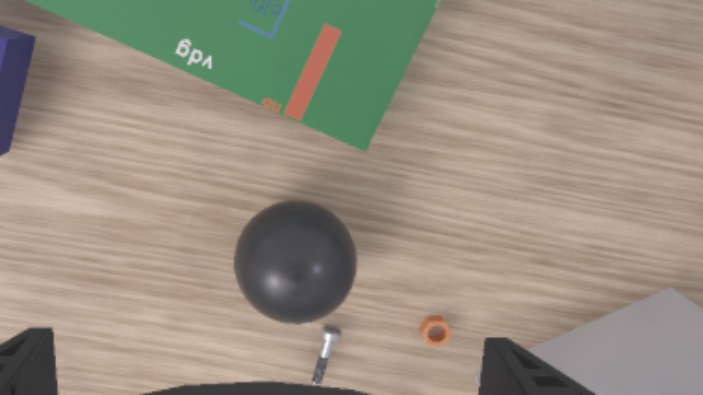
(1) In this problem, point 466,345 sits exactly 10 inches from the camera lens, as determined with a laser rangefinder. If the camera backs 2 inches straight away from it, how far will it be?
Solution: 12 inches.
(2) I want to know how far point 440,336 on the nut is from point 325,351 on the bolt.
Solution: 1.7 inches.
